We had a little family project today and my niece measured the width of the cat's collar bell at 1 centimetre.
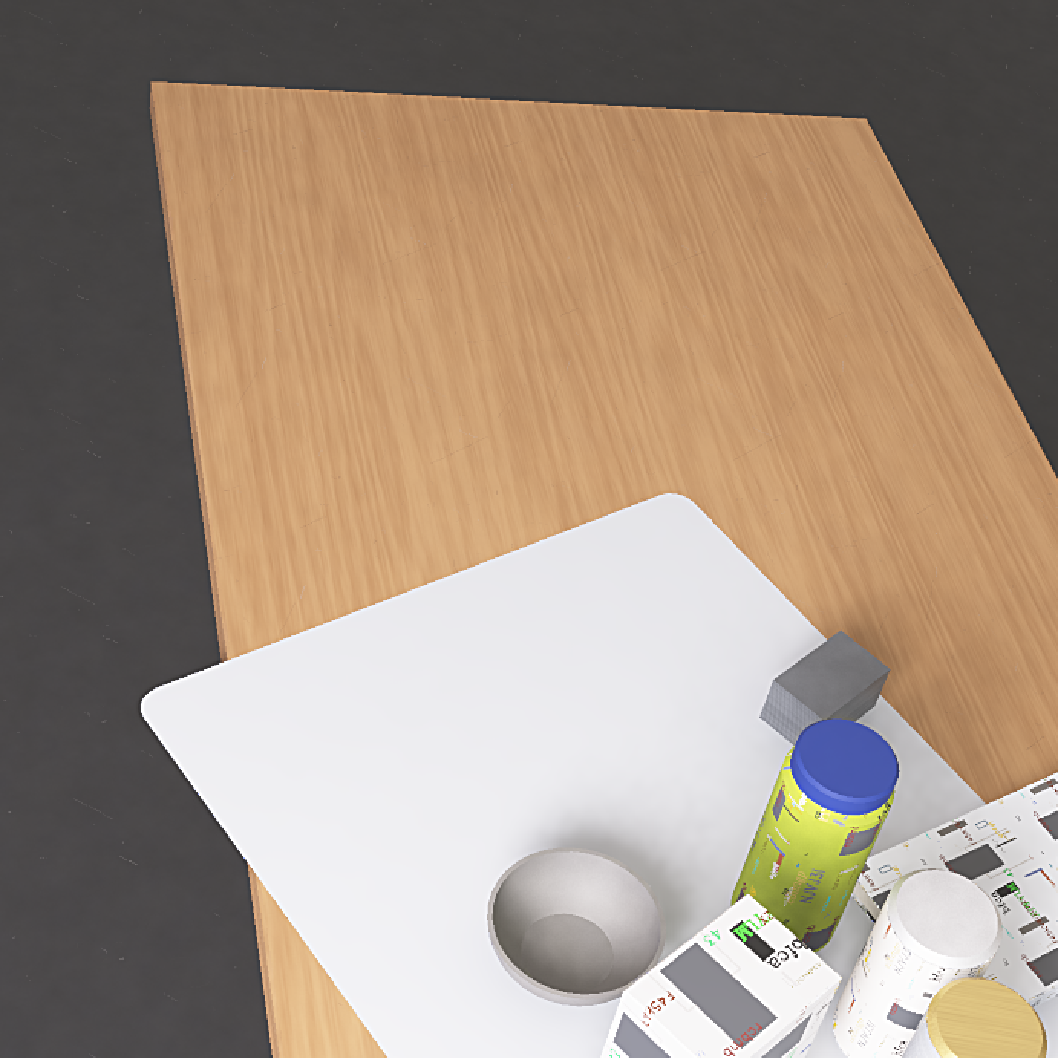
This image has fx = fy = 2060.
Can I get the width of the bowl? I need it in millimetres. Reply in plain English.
The bowl has a width of 101 millimetres.
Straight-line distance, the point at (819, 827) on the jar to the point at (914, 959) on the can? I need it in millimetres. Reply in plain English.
The segment joining the point at (819, 827) on the jar and the point at (914, 959) on the can has a length of 90 millimetres.
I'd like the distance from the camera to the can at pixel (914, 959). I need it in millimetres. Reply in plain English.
The can at pixel (914, 959) is at a depth of 1113 millimetres.
